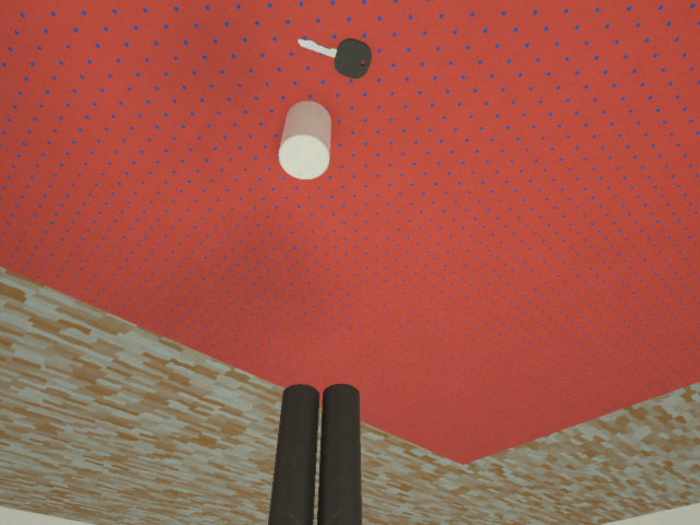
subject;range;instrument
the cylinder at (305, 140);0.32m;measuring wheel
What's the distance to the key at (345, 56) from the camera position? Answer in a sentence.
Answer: It's 0.332m away.
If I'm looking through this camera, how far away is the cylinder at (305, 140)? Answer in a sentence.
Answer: I'll go with the given 0.32m.
